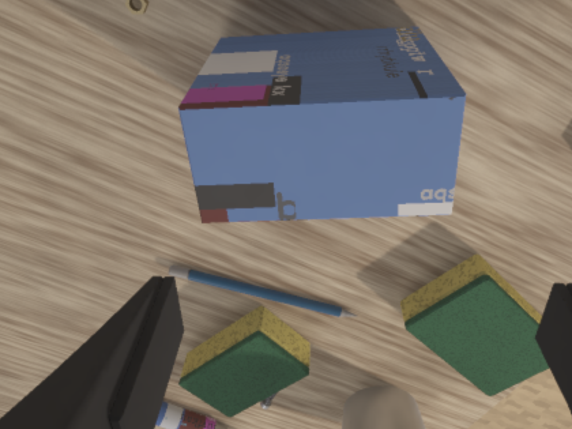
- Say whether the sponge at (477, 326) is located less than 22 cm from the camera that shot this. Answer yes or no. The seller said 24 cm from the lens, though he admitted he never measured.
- no
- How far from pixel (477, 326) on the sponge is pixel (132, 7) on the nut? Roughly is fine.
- Just about 29 cm.
